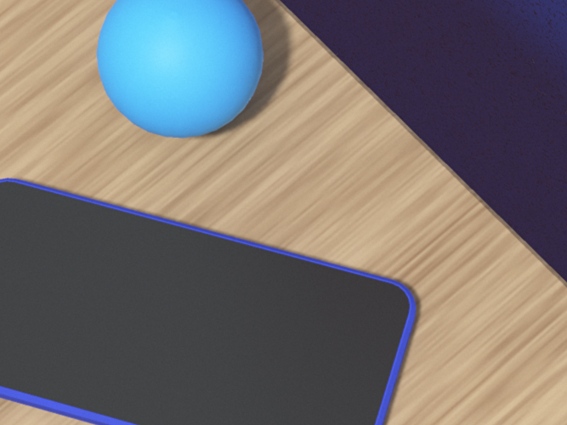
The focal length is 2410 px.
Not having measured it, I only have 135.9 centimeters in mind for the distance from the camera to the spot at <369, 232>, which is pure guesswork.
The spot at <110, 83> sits 81 centimeters from the camera.
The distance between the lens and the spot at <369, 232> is 82.6 centimeters.
